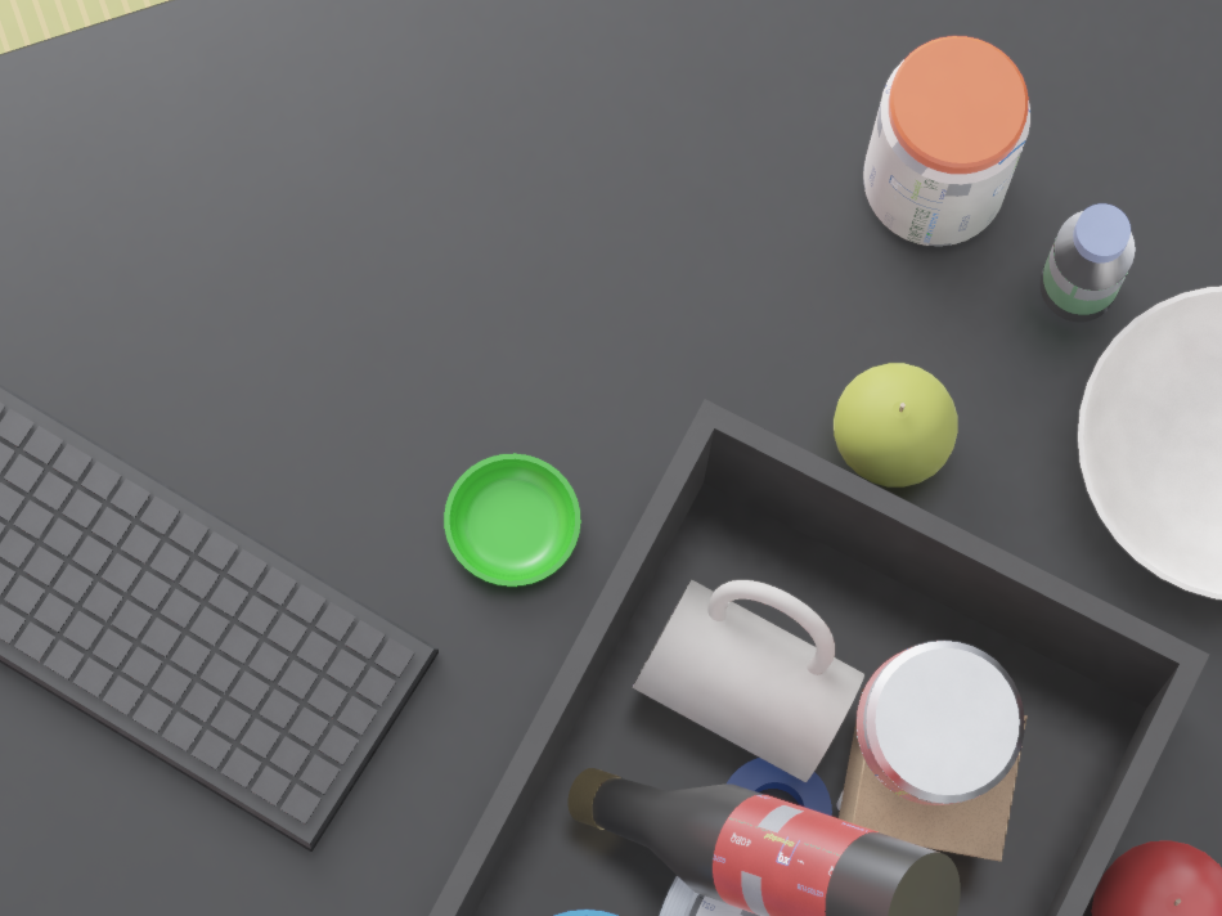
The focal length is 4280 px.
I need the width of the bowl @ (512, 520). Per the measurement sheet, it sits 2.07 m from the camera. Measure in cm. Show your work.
Distance ≈ 207.0 cm, as given
Edge pixels: (444, 519), (579, 519)
Apparent size = 579 - 444 = 135 px
True size = distance * apparent size / focal length = 207.0 * 135 / 4280 = 6.5 cm
